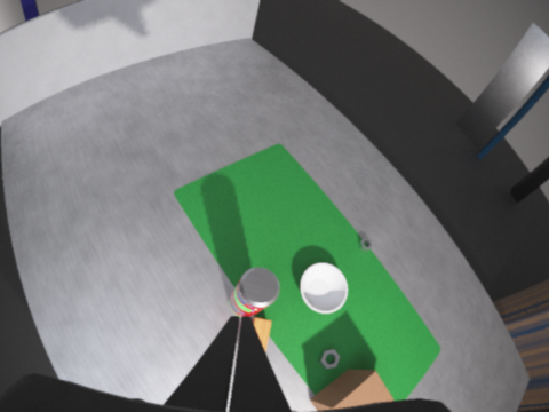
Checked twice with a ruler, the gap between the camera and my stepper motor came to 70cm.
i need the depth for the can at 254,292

33cm

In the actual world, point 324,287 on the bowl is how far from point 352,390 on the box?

20.4cm

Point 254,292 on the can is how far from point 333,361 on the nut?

23.1cm

